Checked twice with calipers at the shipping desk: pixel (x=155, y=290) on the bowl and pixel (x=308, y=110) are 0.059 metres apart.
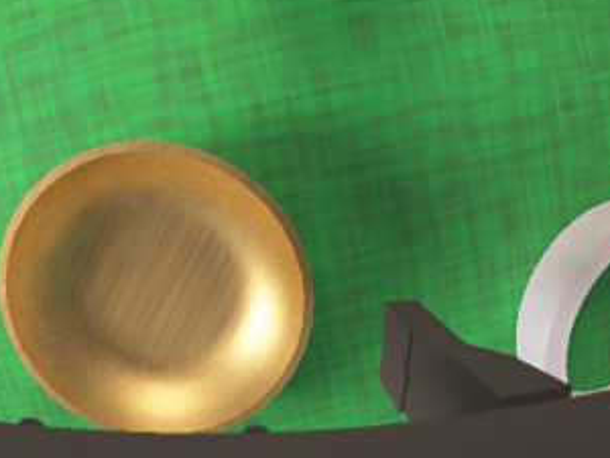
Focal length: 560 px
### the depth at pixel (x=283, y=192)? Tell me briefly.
The distance from the camera to pixel (x=283, y=192) is 0.138 metres.

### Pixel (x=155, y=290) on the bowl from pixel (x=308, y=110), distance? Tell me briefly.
Going straight from pixel (x=155, y=290) on the bowl to pixel (x=308, y=110) covers 0.059 metres.

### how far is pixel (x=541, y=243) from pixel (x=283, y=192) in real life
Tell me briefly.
Measured in 3D, the distance from pixel (x=283, y=192) to pixel (x=541, y=243) is 0.075 metres.

